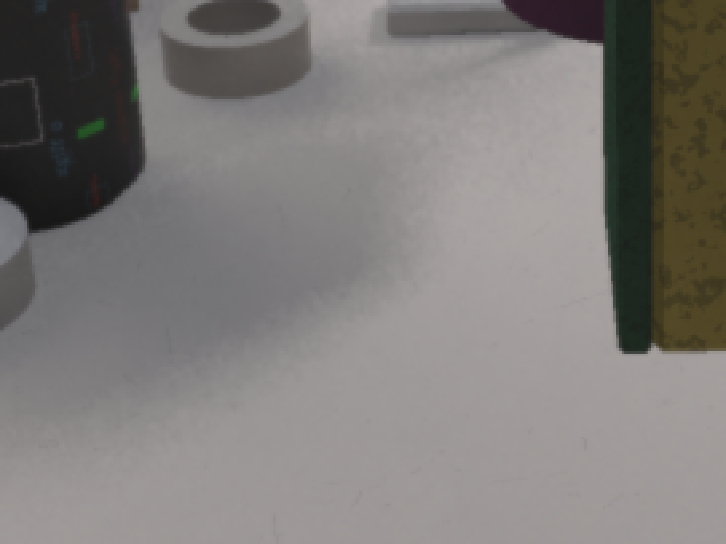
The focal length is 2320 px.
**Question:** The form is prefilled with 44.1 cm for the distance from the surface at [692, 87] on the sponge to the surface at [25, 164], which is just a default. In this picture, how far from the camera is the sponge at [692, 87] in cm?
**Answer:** approx. 38.4 centimetres

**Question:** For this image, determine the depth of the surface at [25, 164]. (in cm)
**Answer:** approx. 68.1 centimetres

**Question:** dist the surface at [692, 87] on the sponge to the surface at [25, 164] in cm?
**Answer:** approx. 33.4 centimetres

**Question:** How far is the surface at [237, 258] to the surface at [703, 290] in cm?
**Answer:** approx. 29.1 centimetres

